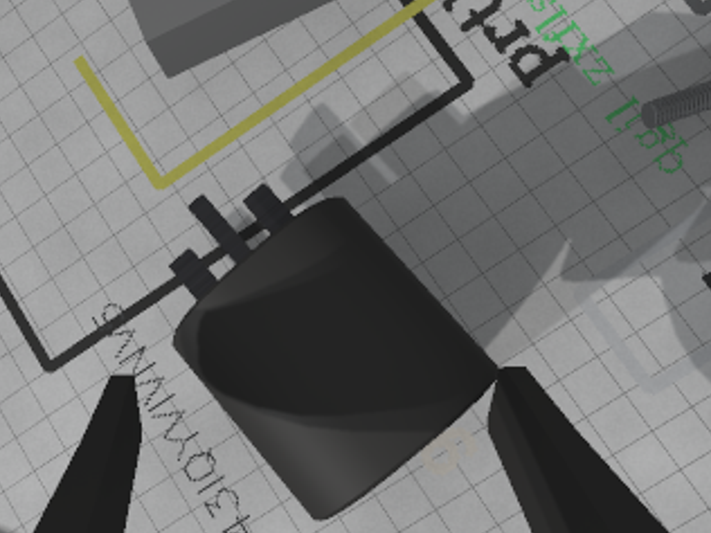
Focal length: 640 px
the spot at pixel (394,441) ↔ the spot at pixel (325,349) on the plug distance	1.9 centimetres
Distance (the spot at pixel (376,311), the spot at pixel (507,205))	6 centimetres
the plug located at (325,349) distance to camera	10.6 centimetres
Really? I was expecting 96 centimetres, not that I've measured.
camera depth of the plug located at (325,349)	10.6 centimetres
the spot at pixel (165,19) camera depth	14.4 centimetres
